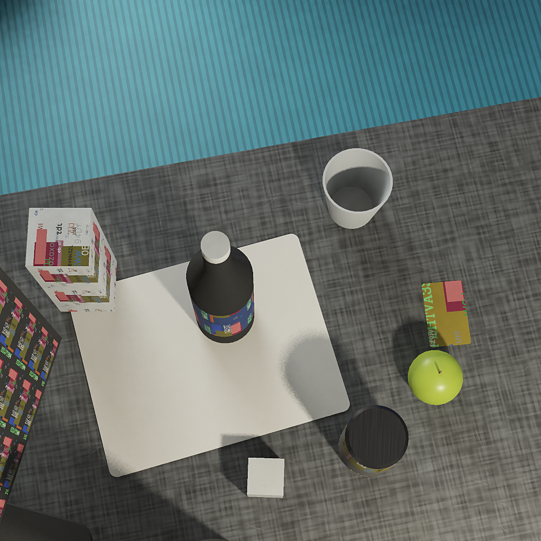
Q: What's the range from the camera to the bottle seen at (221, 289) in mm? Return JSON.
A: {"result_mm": 1117}
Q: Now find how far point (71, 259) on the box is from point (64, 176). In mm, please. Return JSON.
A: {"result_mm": 948}
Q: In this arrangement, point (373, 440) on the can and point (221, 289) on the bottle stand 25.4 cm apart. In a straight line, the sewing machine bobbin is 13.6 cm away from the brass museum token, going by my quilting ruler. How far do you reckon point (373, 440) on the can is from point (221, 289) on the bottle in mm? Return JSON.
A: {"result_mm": 254}
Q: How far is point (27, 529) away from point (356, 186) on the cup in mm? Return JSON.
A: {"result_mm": 610}
